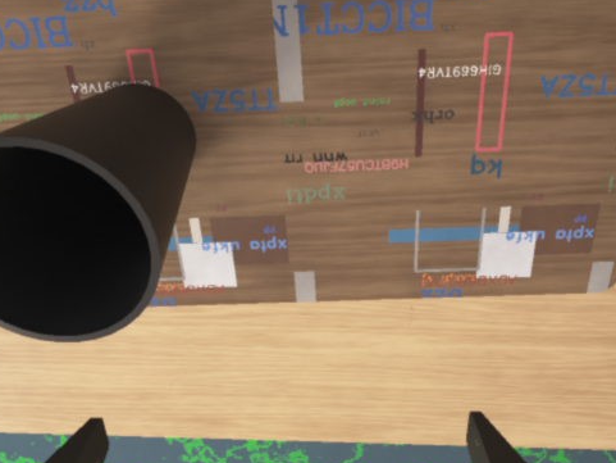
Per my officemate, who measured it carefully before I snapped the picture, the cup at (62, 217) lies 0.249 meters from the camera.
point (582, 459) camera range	1.379 meters
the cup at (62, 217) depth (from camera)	0.249 meters
